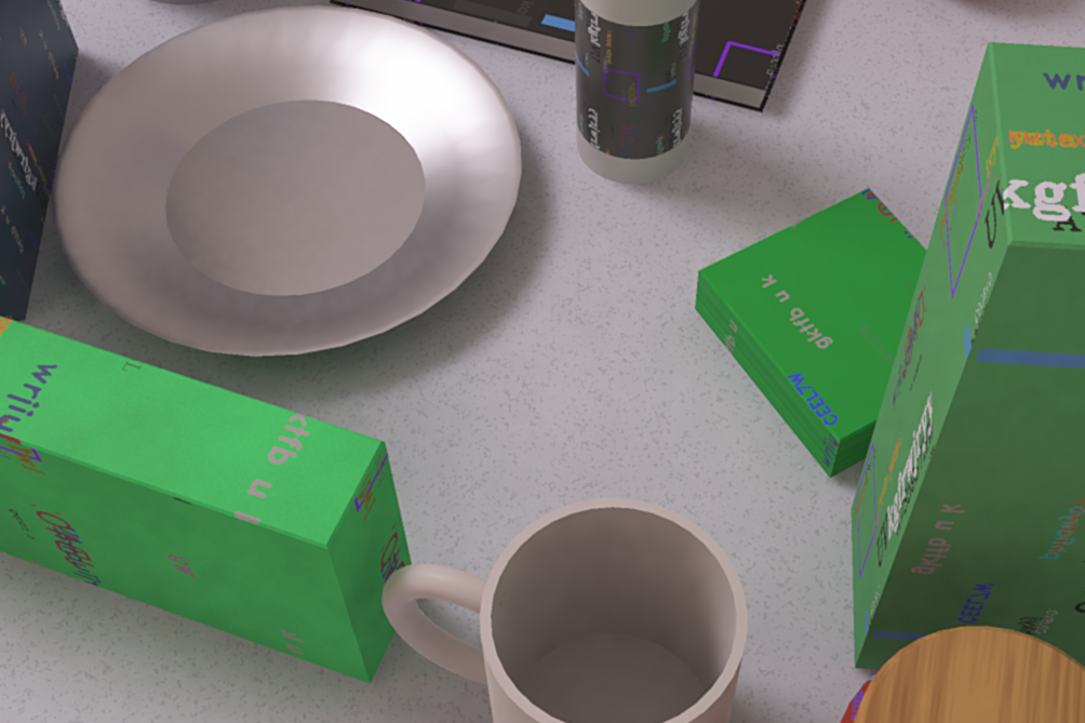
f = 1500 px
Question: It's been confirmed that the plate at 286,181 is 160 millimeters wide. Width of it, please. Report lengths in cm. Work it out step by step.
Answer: True span = 16.0 cm, as given
There's nothing to calculate: the width is 16.0 cm.
